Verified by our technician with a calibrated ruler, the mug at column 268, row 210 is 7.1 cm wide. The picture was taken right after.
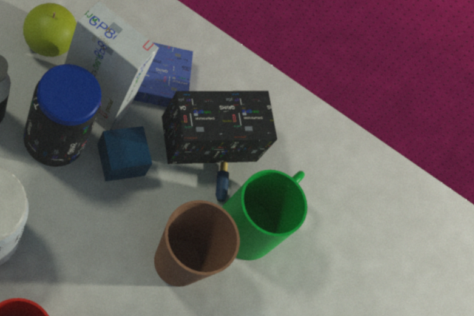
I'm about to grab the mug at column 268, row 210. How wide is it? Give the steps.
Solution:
True size ≈ 7.1 cm, as given
So the width is 7.1 cm.
